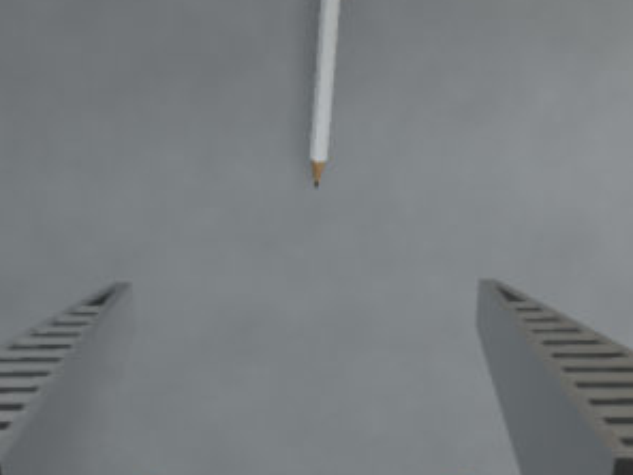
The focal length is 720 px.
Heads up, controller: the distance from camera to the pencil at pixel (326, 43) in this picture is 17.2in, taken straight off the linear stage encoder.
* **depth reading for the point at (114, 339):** 6.4in
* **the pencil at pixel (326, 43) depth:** 17.2in
